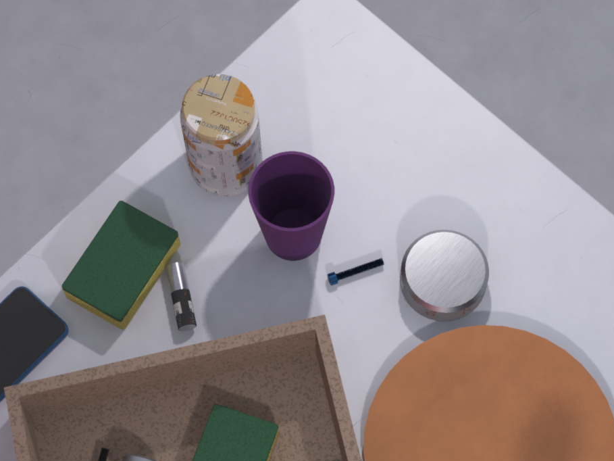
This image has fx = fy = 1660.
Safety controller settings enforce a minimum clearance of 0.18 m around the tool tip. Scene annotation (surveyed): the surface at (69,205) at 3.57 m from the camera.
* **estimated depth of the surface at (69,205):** 3.57 m
